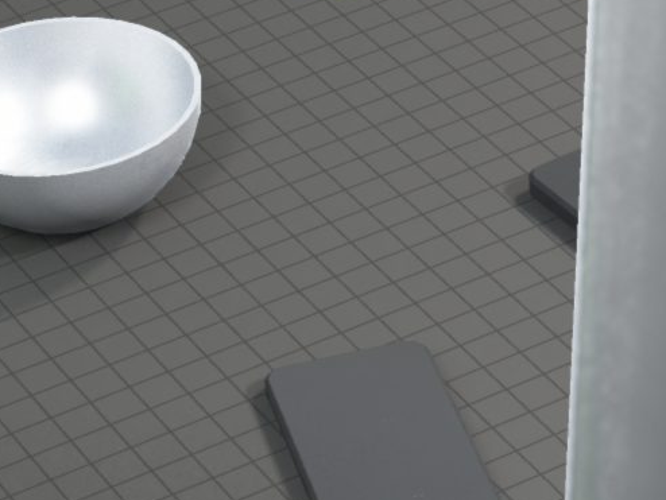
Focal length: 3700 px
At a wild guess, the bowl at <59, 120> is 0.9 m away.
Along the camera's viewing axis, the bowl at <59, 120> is 1.74 m out.
